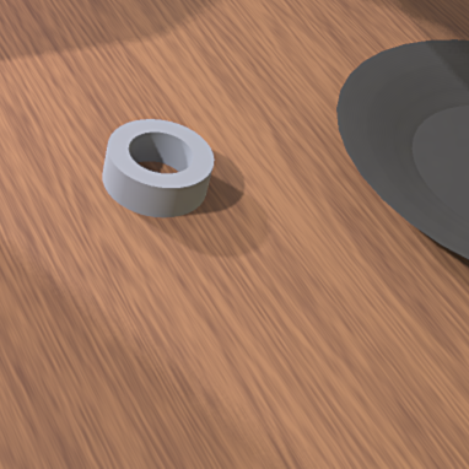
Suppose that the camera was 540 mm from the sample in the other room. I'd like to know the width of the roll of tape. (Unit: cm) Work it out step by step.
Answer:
Distance ≈ 53.4 cm
Edges: (106, 158), (209, 178)
Size in pixels = √((209 − 106)² + (178 − 158)²) = 105 px
Focal length ≈ 1120 px
True size = distance × size in pixels ÷ focal length = 53.4 × 105 ÷ 1120 = 5.0 cm
